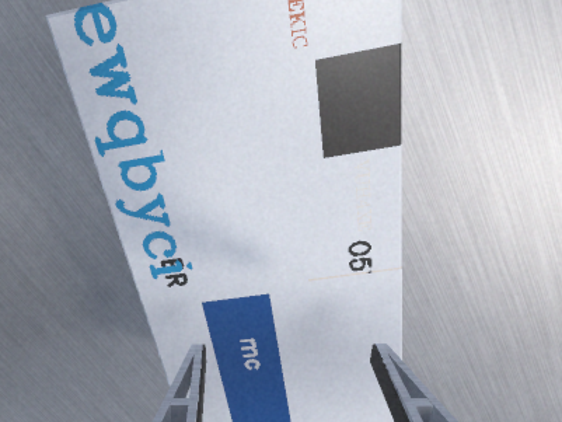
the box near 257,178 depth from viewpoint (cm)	11.6
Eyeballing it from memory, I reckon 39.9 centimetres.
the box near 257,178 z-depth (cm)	11.6
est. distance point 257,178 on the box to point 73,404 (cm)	19.5
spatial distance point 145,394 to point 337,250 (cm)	16
